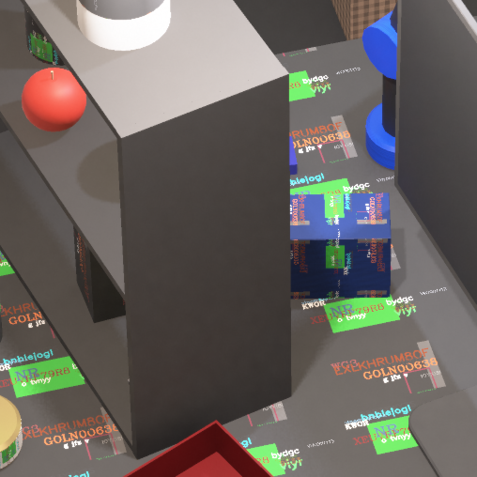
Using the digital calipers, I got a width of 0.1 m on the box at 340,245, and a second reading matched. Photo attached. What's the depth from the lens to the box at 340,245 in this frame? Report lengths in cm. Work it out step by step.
Physical size = 10.0 cm (from the question)
Opposite edges: (290, 246), (391, 246)
Apparent size = 391 - 290 = 101 px
Focal length ≈ 4130 px
Distance = focal length · physical size / apparent size = 4130 · 10.0 / 101 = 408.9 cm
